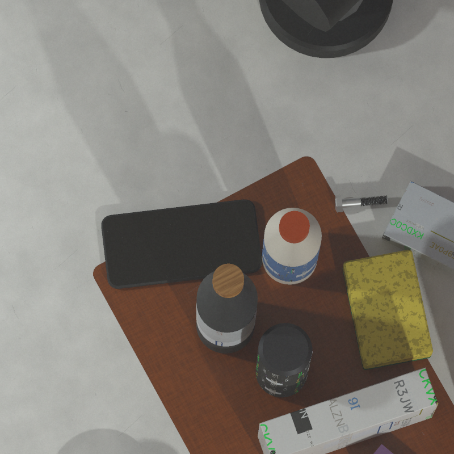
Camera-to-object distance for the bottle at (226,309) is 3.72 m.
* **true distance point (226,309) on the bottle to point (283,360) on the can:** 0.1 m
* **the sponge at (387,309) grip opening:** 0.09 m
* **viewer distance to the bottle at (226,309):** 3.72 m
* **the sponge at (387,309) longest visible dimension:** 0.14 m
